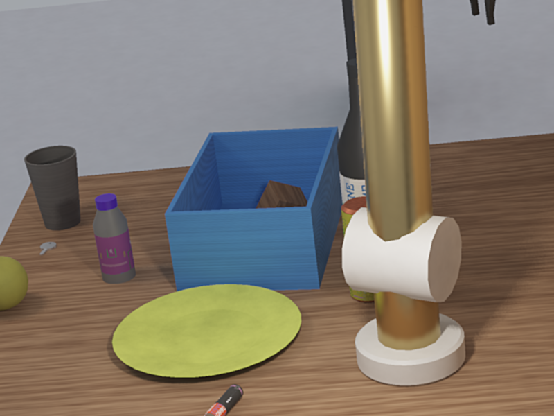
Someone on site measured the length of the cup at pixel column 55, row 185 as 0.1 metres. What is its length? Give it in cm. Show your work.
Physical size ≈ 10.0 cm (as stated)
So the length is 10.0 cm.
